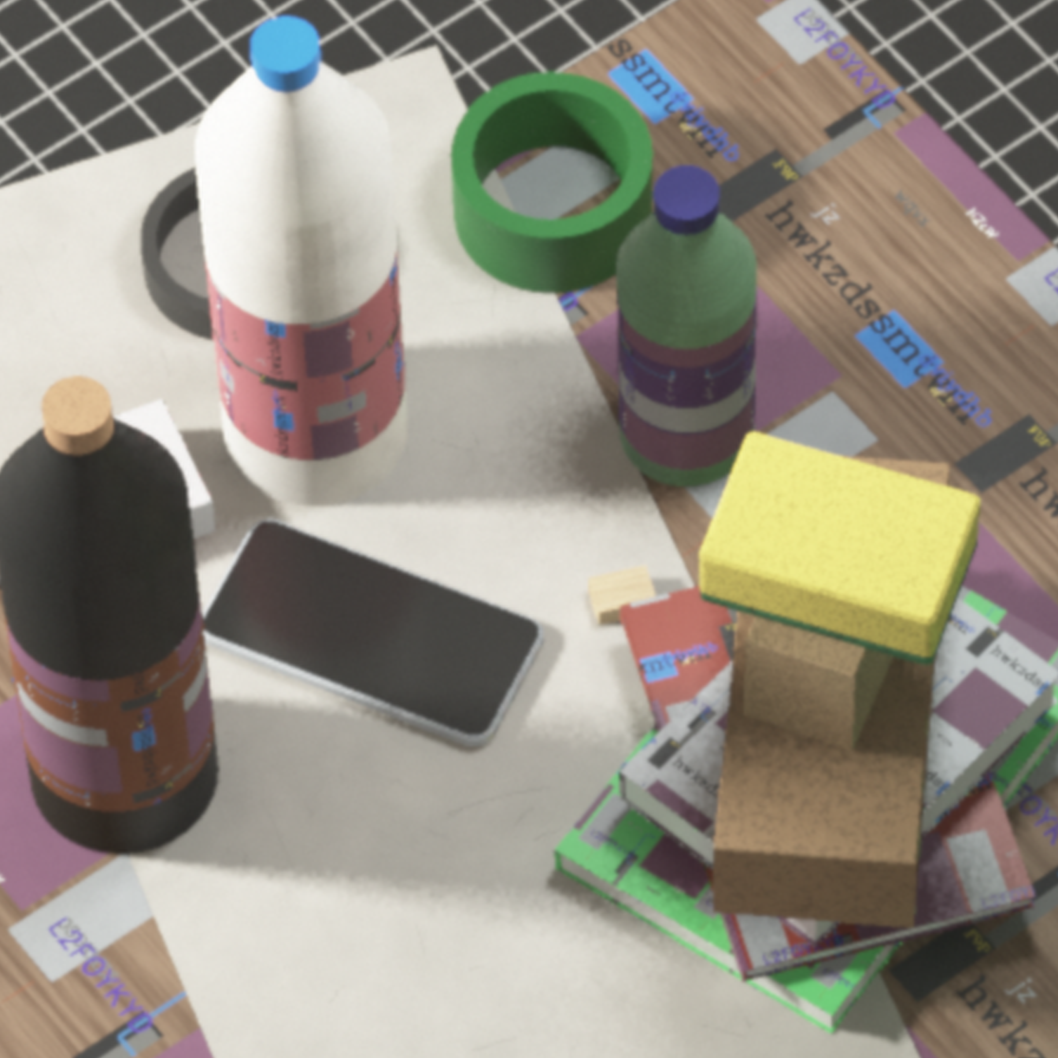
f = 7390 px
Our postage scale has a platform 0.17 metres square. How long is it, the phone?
around 0.15 metres
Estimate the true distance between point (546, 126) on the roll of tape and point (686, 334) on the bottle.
around 0.24 metres
